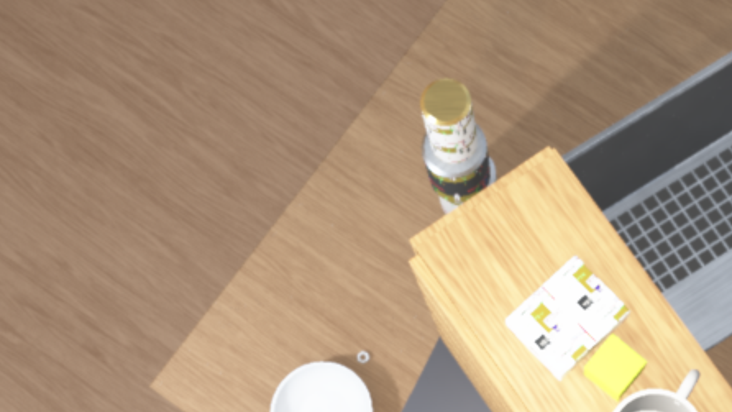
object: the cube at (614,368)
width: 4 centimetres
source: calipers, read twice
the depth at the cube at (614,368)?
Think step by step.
Real size ≈ 4.0 cm (your figure)
Endpoints: (597, 353), (632, 381)
Size in the image = √((632 − 597)² + (381 − 353)²) = 45 px
Focal length ≈ 1480 px
Depth = focal length × real size / size in the image = 1480 × 4.0 / 45 = 131.6 cm
